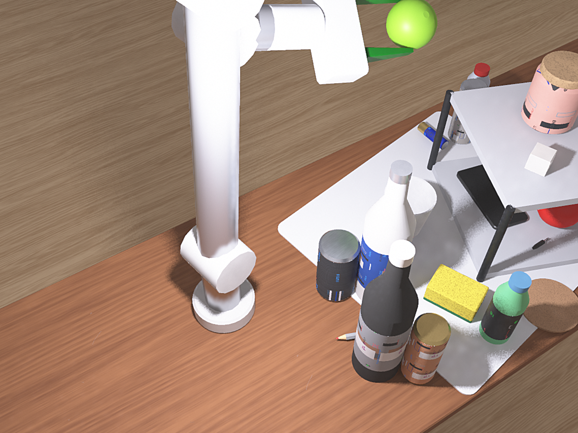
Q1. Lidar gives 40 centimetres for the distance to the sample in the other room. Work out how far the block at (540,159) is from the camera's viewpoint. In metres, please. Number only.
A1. 1.009

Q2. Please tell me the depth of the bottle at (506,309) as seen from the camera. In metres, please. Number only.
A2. 0.982

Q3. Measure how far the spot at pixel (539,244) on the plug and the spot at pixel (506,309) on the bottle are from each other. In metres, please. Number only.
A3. 0.231

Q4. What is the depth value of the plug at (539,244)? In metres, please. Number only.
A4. 1.16

